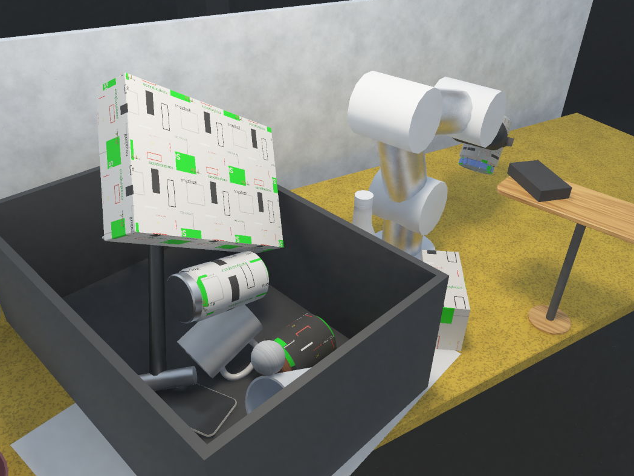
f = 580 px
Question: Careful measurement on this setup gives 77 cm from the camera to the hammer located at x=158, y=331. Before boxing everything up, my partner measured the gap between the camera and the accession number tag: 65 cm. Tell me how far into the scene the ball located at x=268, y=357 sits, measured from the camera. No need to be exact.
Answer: 61 cm.

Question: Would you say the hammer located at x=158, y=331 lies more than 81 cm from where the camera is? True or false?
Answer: false

